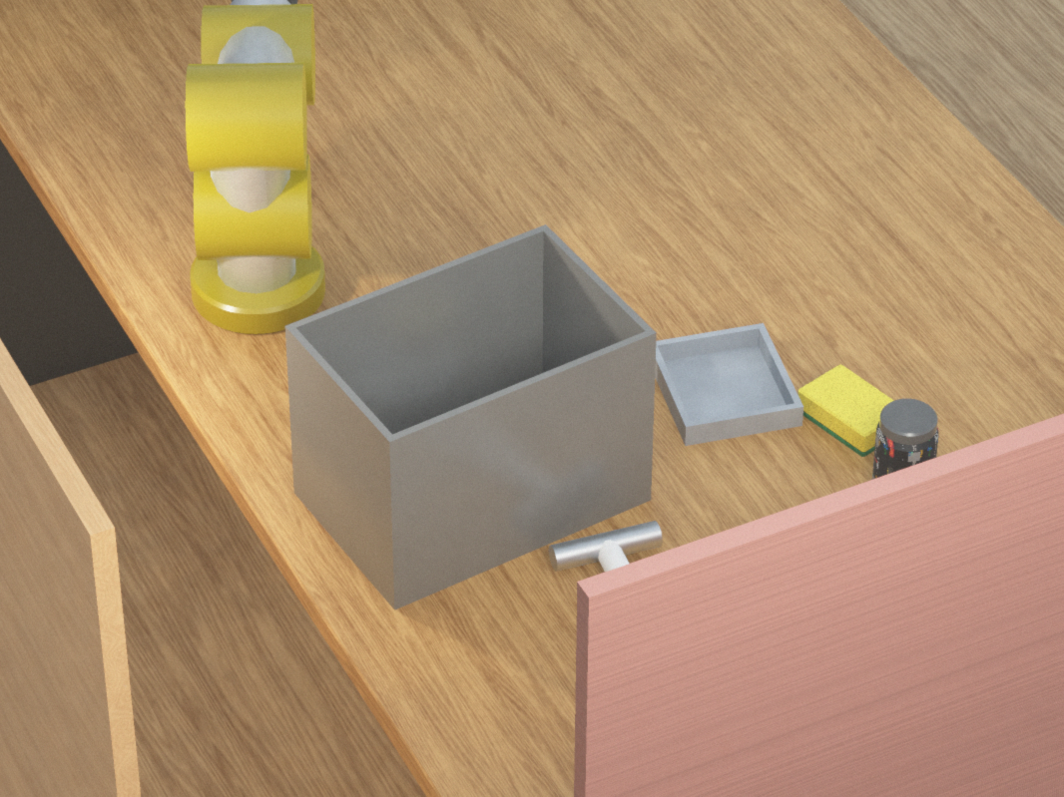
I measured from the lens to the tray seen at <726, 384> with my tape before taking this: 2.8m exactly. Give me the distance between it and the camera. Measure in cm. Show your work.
Depth = 280.0 cm (given)
Answer: 280.0 cm
